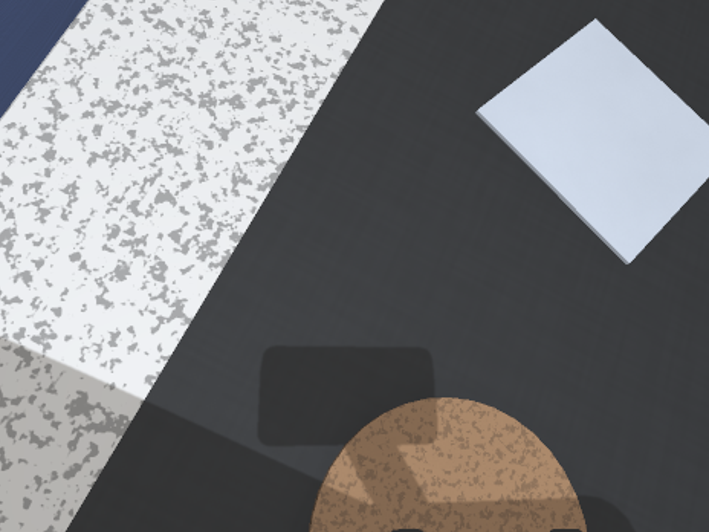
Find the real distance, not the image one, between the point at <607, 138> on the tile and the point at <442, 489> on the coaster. 176 millimetres
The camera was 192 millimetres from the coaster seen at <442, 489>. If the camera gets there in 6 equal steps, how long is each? 32 millimetres
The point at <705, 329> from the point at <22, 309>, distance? 268 millimetres
